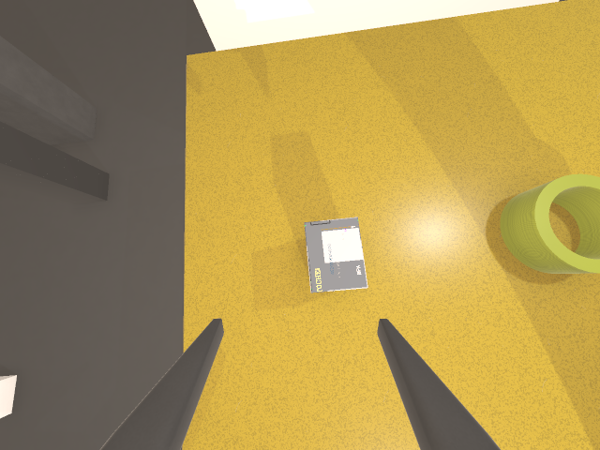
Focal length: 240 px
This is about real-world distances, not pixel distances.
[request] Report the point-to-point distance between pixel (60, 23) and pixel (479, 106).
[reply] 2493 millimeters
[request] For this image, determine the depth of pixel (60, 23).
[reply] 1568 millimeters
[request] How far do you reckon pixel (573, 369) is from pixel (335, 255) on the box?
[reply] 298 millimeters
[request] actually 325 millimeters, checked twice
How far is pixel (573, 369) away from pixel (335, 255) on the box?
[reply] 325 millimeters
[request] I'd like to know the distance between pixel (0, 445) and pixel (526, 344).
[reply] 2161 millimeters
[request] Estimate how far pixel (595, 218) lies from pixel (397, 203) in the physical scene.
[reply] 230 millimeters
